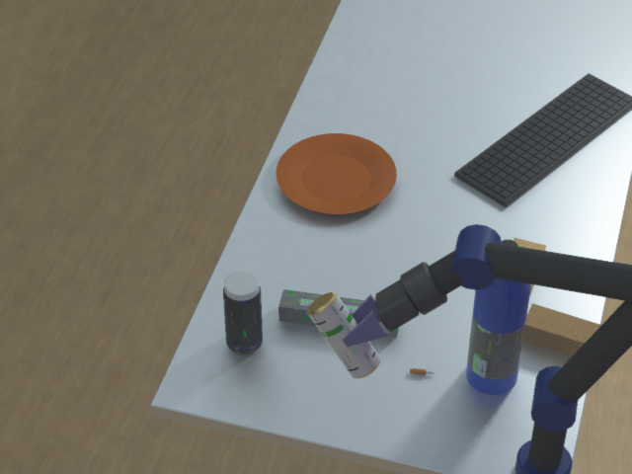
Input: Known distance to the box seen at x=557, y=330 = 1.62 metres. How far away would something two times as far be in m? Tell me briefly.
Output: That comes to 3.24 metres.
